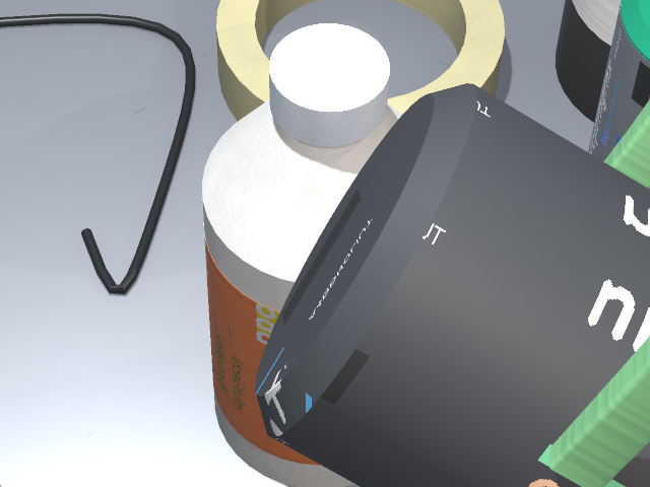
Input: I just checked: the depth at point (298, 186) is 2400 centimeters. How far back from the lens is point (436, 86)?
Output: approximately 59.9 centimeters
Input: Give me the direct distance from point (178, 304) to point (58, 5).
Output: approximately 14.8 centimeters
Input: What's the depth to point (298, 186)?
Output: Roughly 43.6 centimeters. The 2400 centimeters figure must have the wrong number or unit.
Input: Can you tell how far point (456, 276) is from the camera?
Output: approximately 30.9 centimeters
